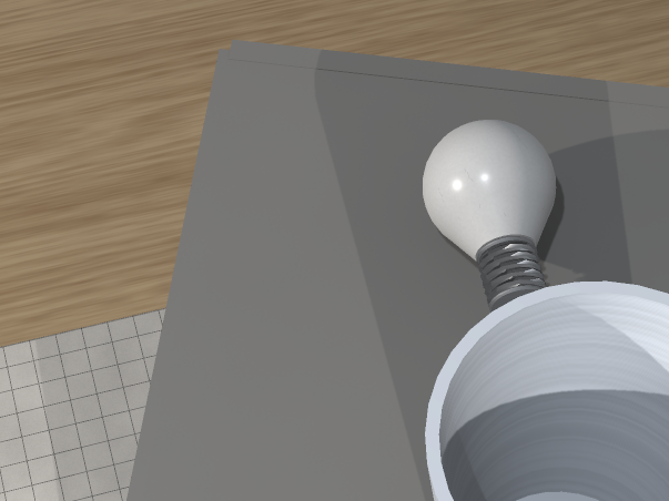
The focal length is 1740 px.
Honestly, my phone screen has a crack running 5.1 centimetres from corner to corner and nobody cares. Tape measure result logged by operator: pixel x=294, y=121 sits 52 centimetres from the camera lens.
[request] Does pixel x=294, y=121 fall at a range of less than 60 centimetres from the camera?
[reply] Yep
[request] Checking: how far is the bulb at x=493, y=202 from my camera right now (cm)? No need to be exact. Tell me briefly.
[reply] The camera is 47 centimetres from the bulb at x=493, y=202.
